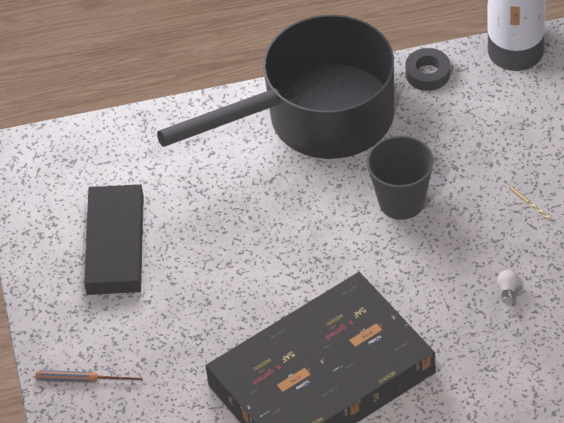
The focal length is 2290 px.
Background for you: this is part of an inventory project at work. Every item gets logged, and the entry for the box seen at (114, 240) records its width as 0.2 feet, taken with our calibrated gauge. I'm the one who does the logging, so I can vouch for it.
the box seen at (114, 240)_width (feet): 0.2
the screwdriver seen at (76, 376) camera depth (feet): 7.9
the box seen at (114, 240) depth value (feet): 8.2
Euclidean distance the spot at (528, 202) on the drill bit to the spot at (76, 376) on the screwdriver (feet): 1.8
